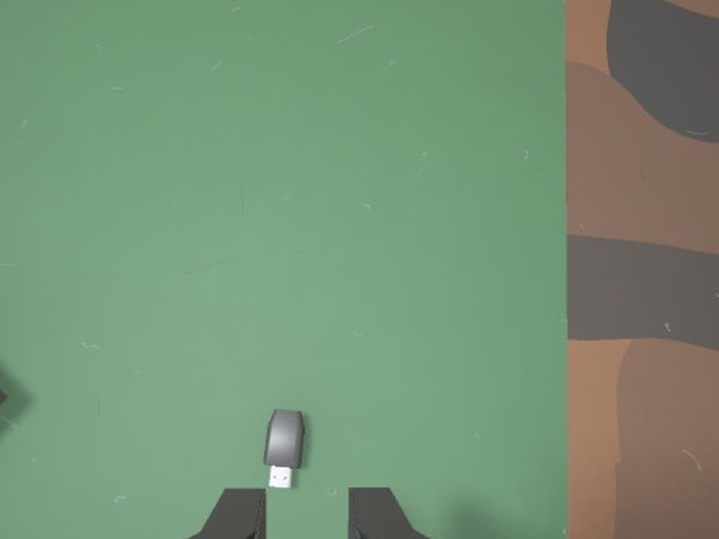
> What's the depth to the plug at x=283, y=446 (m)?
about 0.175 m
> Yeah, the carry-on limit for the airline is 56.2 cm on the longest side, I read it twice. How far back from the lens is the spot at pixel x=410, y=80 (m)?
about 0.245 m
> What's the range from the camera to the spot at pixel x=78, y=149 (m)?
about 0.234 m
